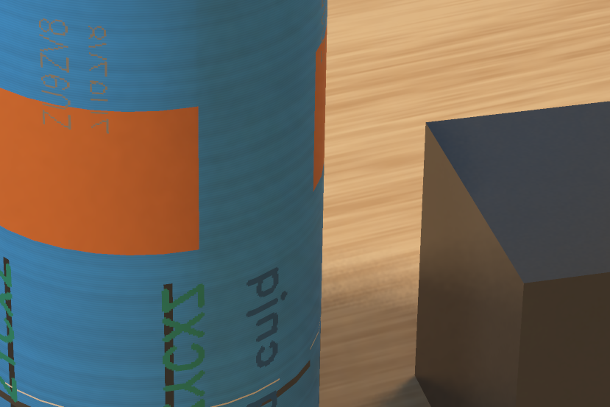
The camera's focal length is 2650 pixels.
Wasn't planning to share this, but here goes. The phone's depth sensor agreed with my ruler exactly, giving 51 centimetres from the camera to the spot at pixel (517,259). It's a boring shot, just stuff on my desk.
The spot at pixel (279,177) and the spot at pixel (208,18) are 4 centimetres apart.
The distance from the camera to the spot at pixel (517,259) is 51 centimetres.
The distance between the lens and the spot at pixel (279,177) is 50 centimetres.
